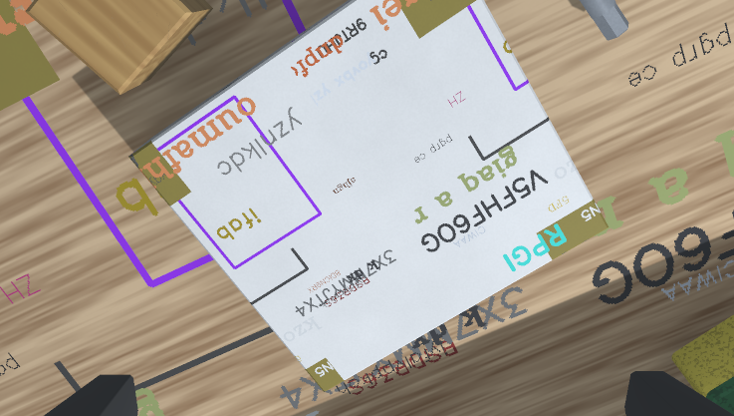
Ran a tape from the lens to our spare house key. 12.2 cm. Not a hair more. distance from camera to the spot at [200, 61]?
approximately 22.7 cm
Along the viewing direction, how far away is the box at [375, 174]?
approximately 21.5 cm
